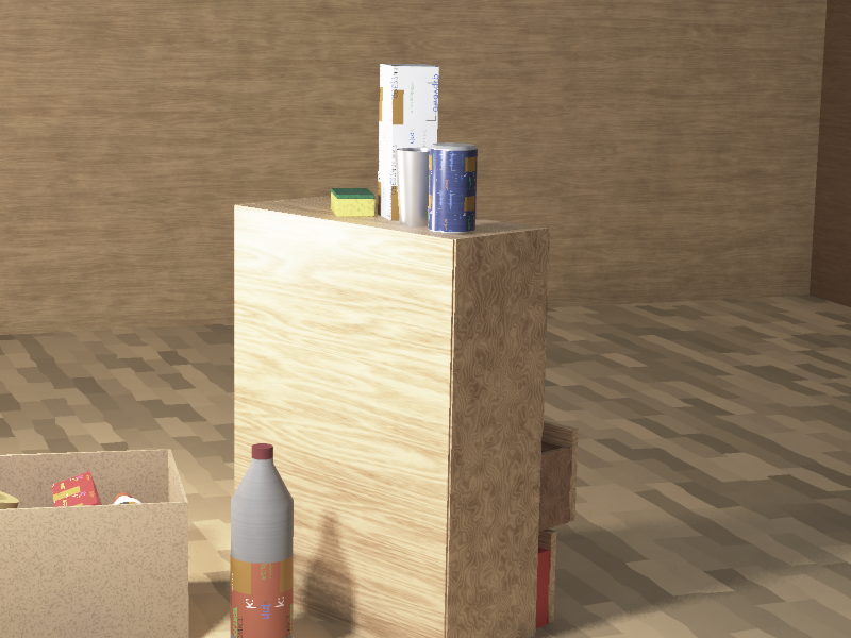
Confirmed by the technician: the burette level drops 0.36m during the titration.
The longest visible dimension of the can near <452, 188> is 0.13m.
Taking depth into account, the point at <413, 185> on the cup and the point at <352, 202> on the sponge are 0.14m apart.
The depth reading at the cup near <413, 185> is 2.58m.
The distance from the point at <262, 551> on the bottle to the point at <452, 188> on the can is 0.57m.
